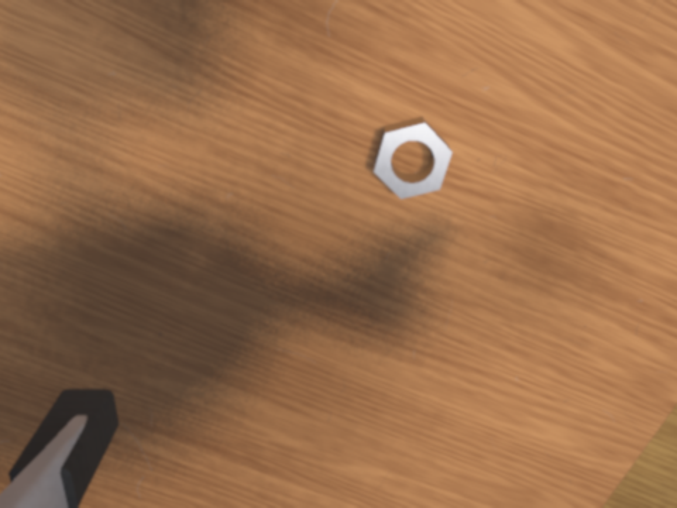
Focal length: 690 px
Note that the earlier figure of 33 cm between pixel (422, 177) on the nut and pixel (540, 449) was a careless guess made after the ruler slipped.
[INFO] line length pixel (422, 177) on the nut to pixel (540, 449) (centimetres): 14.6
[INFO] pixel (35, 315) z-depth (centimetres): 29.6
